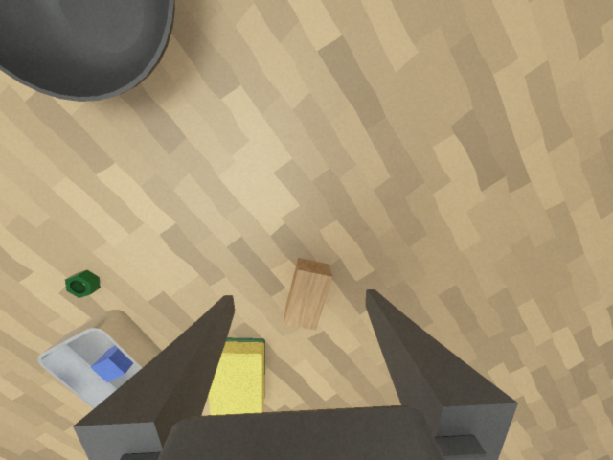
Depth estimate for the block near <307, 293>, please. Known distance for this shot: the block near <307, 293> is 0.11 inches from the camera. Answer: That 0.11 inches doesn't fit this picture. I'd estimate 10 inches.
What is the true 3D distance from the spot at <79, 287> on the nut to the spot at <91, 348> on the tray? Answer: 4 inches
